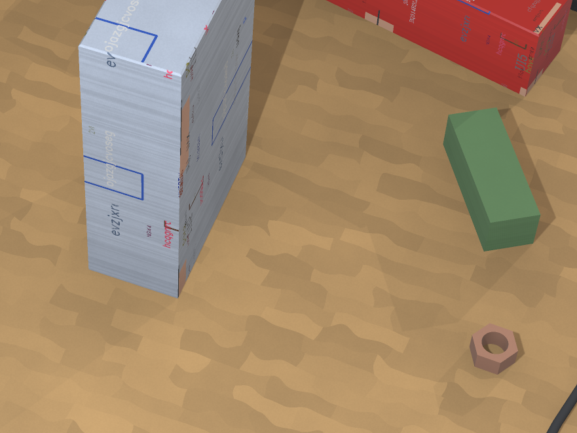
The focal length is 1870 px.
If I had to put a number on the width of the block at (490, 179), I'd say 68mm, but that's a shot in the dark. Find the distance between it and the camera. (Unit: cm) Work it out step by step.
Actual span ~ 3.2 cm
Edge pixels: (461, 190), (521, 167)
Span in the image = sqrt((521 - 461)**2 + (190 - 167)**2) = 64 px
Depth = focal length * actual span / span in the image = 1870 * 3.2 / 64 = 93.5 cm
